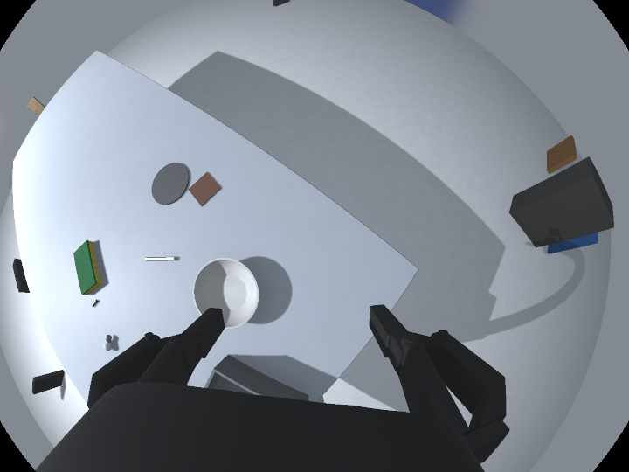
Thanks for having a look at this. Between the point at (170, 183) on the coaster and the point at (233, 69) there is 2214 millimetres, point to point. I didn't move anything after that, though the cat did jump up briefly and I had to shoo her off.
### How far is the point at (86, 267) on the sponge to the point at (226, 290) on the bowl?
I get 483 millimetres.

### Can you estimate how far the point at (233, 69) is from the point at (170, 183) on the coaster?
I'll go with the given 2214 millimetres.

